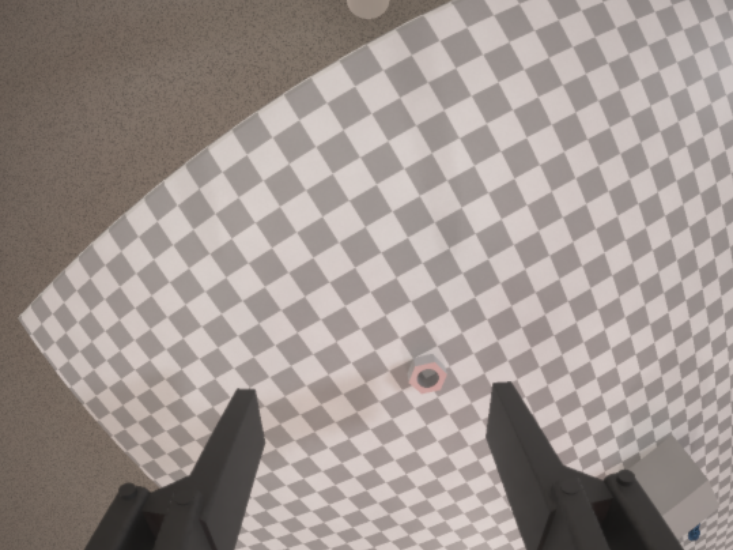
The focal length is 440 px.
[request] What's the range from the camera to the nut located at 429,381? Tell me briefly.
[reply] 16.5 centimeters.
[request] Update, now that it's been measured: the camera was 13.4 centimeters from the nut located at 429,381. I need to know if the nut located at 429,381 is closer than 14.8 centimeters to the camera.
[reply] yes
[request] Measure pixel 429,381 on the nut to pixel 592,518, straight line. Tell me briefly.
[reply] I get 7.8 centimeters.
